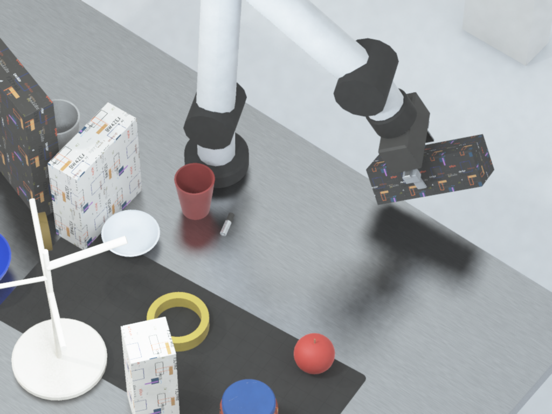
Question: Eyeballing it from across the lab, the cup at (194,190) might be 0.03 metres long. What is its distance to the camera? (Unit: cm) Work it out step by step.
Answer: True size ~ 9.5 cm
Edges: (194, 163), (194, 219)
Size in pixels = 219 - 163 = 56 px
Focal length ~ 2250 px
Depth = focal length * true size / size in pixels = 2250 * 9.5 / 56 = 381.7 cm
